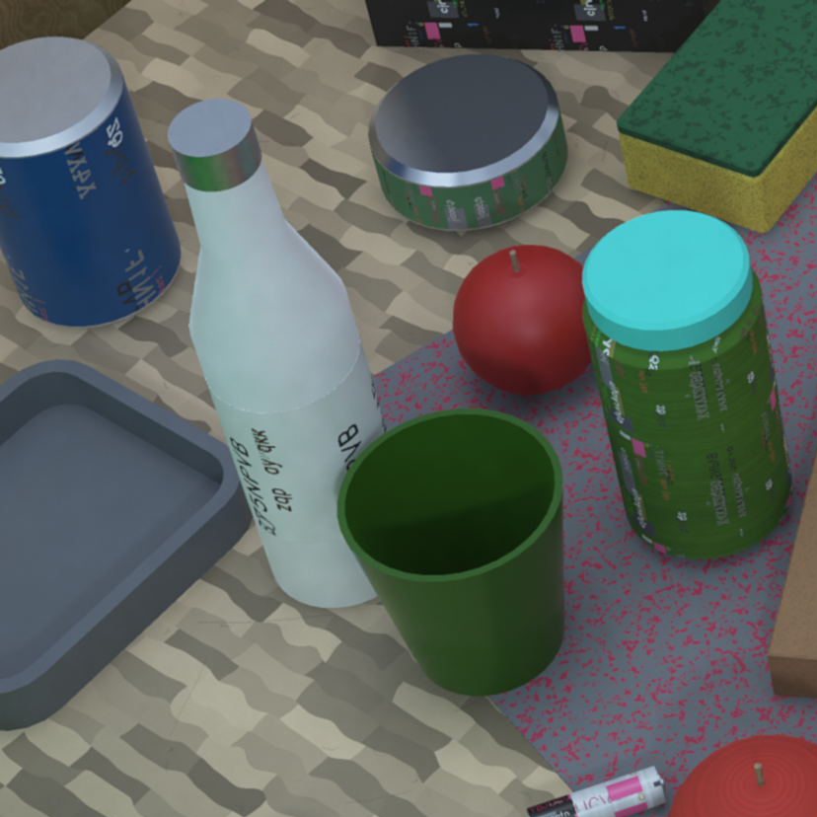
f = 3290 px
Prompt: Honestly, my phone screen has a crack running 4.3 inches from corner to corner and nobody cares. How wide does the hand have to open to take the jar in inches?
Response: 2.6 inches

